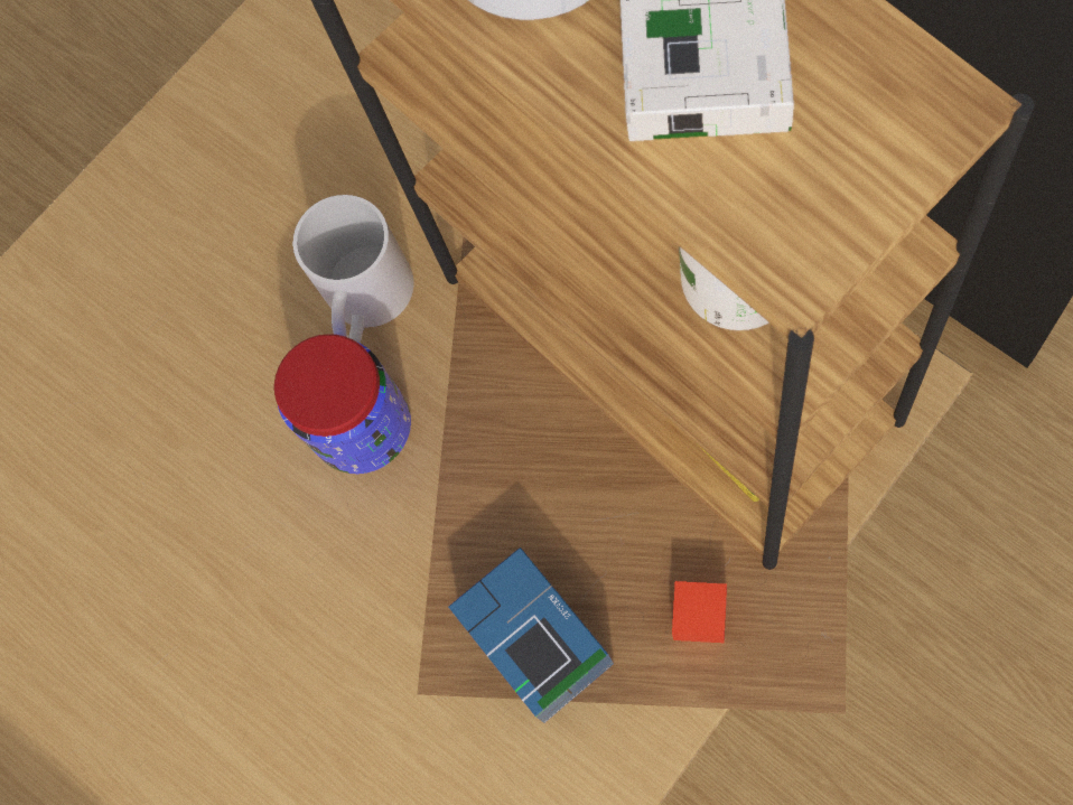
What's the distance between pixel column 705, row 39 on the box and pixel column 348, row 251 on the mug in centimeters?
About 64.8 centimeters.
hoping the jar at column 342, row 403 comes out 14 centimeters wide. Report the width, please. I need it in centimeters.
My estimate is 7.9 centimeters.
